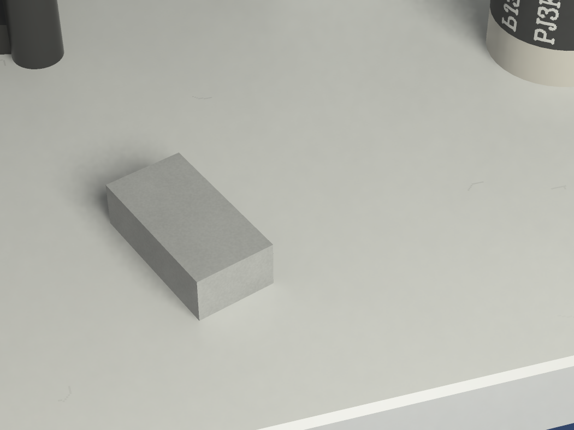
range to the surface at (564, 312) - 388 mm.
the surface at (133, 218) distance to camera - 396 mm.
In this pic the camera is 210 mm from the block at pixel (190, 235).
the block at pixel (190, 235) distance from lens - 210 mm.
